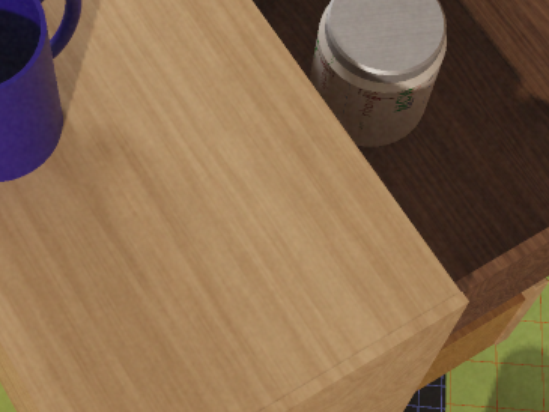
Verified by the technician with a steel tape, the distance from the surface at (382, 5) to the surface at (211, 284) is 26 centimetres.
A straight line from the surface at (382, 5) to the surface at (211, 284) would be 26 centimetres long.
